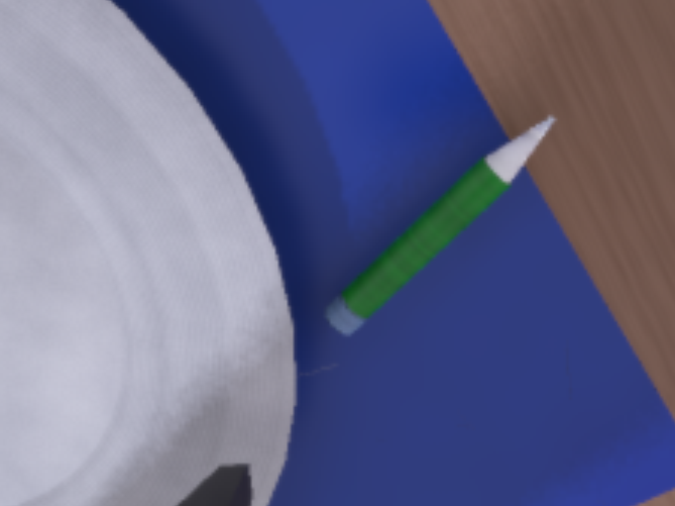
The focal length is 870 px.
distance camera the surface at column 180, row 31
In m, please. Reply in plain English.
The z-distance from the camera to the surface at column 180, row 31 is 0.24 m.

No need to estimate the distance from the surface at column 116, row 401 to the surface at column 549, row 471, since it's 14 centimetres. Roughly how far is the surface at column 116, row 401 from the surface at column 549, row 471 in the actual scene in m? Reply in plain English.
Between the surface at column 116, row 401 and the surface at column 549, row 471, the distance is 0.14 m.

